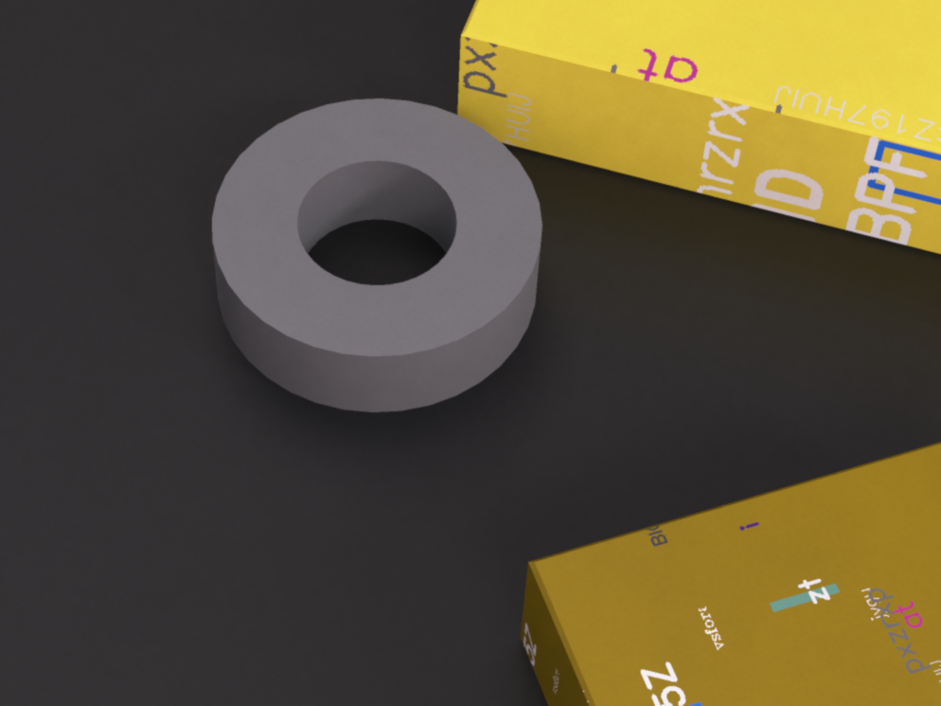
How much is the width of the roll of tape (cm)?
6
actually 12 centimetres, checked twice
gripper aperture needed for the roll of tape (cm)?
12
